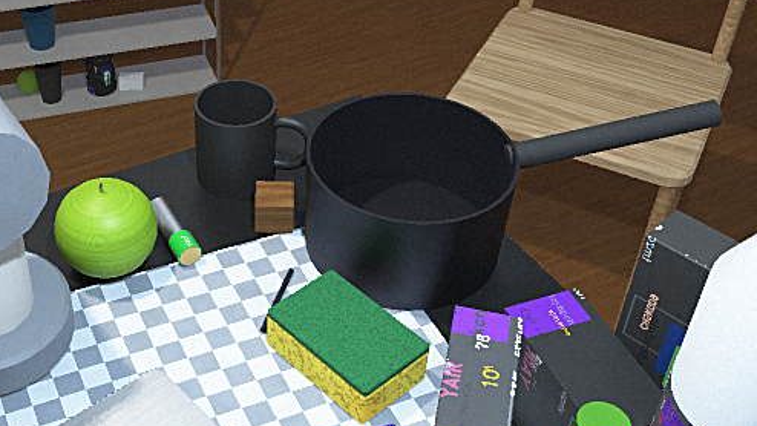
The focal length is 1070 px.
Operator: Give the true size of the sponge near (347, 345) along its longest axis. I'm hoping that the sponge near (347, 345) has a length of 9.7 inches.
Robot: 4.4 inches
